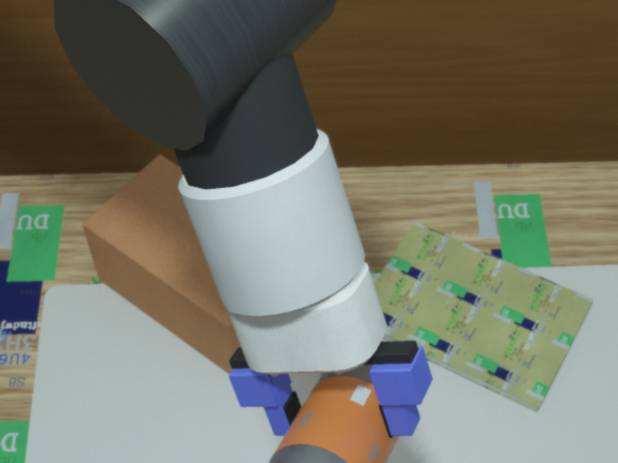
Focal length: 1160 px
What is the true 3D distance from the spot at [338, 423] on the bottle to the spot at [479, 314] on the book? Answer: about 46.9 cm
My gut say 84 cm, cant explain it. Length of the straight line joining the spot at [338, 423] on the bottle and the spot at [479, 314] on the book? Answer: about 46.9 cm
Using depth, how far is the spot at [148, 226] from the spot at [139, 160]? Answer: about 43.6 cm
